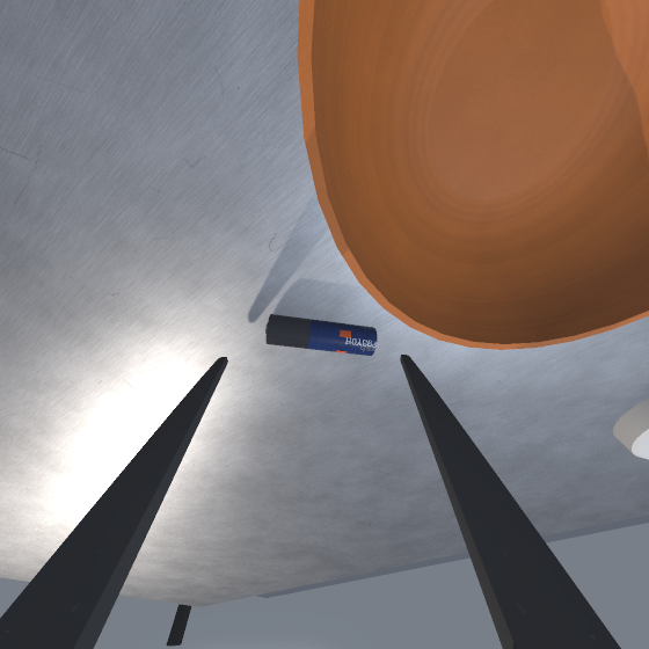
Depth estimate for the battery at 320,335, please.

Approximately 144 mm.

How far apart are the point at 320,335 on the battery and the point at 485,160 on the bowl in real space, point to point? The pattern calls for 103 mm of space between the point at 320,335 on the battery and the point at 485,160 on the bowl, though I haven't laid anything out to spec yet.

112 mm

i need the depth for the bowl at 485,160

Estimated at 108 mm.

